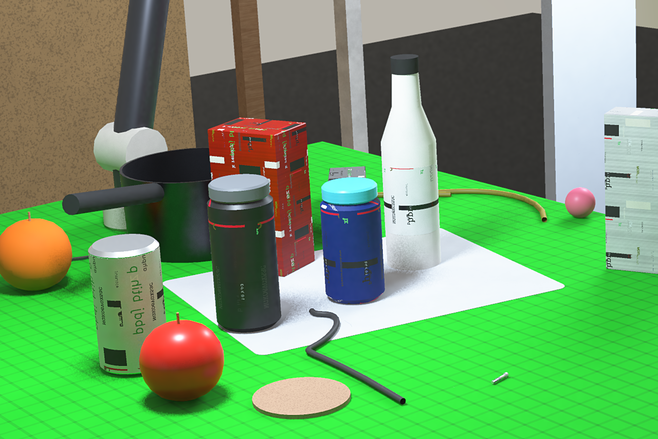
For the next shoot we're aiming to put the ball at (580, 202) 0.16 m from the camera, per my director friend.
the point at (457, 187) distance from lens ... 2.1 m
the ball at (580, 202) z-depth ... 1.91 m
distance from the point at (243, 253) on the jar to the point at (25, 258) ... 0.29 m
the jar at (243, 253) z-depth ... 1.58 m
